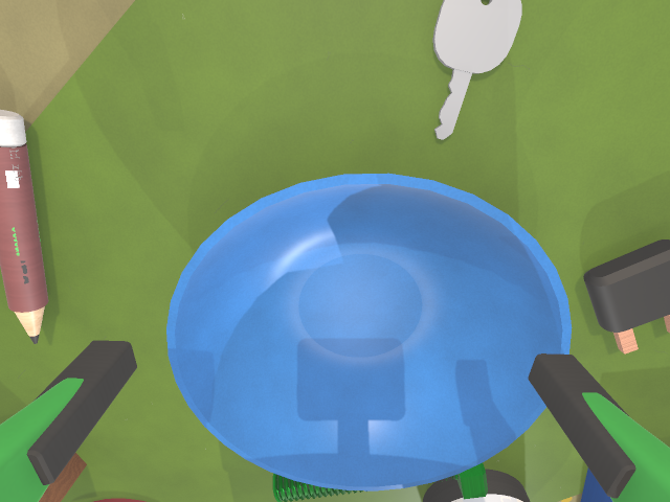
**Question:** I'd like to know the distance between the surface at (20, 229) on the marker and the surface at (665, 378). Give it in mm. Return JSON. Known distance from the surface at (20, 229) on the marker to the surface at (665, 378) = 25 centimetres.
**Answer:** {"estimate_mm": 250}

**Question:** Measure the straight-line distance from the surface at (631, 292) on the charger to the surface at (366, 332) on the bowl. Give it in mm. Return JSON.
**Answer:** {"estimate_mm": 90}

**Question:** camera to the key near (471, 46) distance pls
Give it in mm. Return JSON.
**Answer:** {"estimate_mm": 92}

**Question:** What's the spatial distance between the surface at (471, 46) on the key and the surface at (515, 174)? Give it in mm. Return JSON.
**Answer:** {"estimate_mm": 41}

